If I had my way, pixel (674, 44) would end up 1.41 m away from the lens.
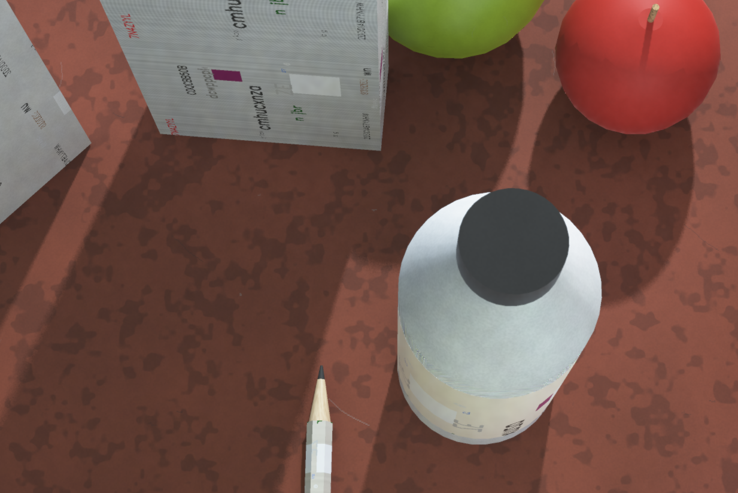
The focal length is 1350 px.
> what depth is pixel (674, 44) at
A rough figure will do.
Its depth is about 0.5 m.
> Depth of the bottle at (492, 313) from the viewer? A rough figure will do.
Close to 0.38 m.
